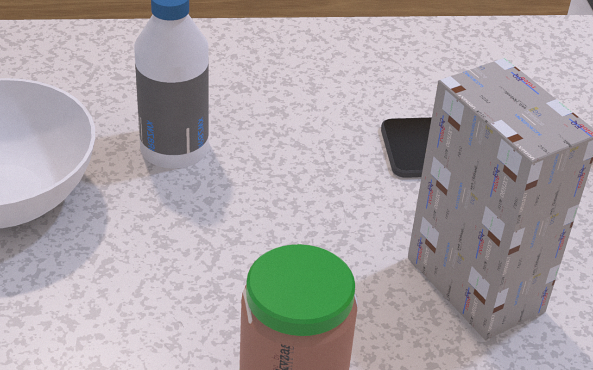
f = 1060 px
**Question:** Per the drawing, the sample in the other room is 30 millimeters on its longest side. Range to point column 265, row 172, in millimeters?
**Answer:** The depth at point column 265, row 172 is 917 millimeters.

